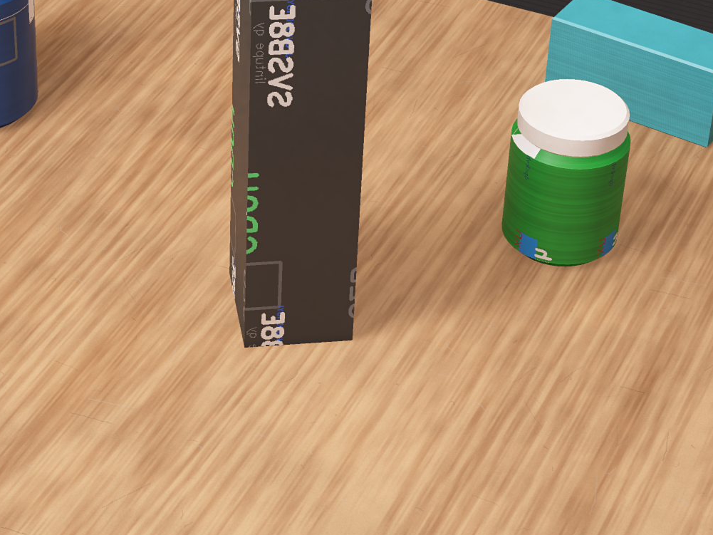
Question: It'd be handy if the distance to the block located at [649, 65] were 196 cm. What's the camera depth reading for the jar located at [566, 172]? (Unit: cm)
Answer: 131.2 cm

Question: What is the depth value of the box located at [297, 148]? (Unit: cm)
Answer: 120.7 cm

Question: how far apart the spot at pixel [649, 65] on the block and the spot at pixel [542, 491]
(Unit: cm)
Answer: 37.1 cm

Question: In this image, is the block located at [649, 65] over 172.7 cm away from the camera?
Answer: No

